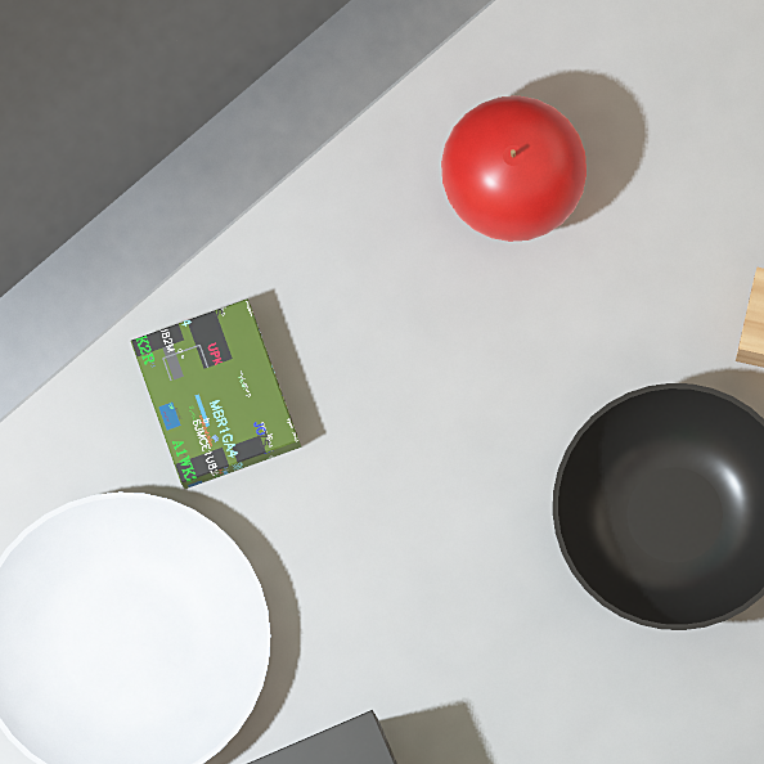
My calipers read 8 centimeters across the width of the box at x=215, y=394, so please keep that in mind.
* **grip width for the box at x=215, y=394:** 8 centimeters
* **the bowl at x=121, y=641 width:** 19 centimeters
